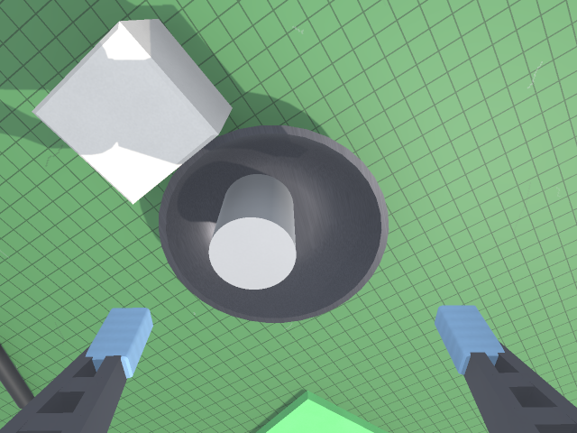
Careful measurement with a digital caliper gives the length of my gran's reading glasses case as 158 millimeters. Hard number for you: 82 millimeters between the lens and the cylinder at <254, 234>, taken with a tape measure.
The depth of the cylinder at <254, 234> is 82 millimeters.
